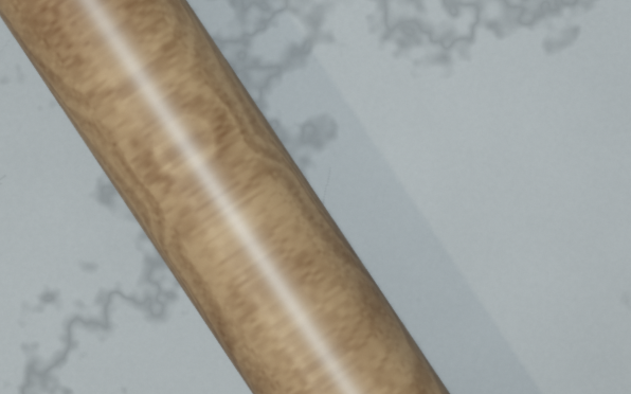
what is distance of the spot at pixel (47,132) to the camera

roughly 502 mm

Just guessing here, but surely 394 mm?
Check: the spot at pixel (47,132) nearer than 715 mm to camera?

yep

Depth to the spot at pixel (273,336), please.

roughly 477 mm

